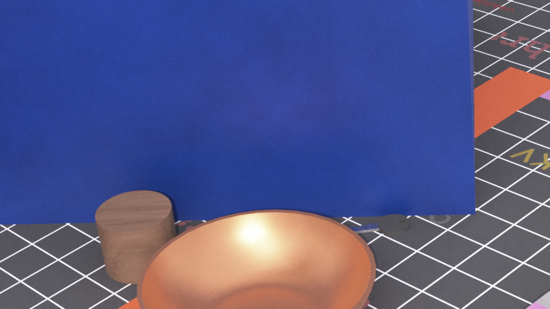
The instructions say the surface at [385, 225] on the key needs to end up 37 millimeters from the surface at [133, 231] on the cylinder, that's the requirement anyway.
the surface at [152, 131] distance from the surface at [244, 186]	70 millimeters
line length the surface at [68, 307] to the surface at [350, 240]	179 millimeters
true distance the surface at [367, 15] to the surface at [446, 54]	54 millimeters
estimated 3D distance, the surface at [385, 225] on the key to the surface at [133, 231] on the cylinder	163 millimeters
